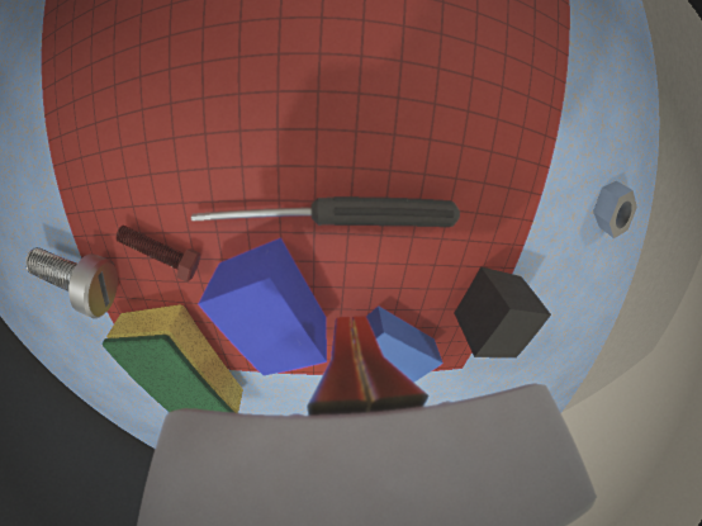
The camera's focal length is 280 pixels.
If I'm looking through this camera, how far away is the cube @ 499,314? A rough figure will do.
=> 13 cm
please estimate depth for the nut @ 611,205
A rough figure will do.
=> 12 cm
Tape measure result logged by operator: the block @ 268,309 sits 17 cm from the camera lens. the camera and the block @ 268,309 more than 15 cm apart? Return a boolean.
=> true
